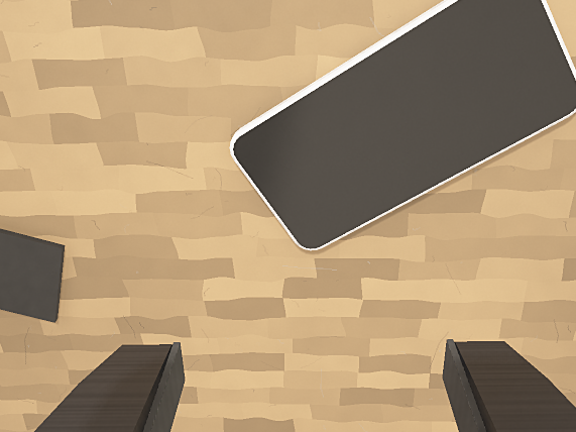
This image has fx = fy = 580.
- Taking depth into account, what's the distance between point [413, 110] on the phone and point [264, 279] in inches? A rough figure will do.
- About 5 inches.
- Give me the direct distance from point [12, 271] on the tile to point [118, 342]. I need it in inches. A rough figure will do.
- About 3 inches.
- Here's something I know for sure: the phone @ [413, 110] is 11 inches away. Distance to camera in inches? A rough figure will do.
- 11 inches.
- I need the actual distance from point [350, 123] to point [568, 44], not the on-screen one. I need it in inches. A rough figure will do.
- About 4 inches.
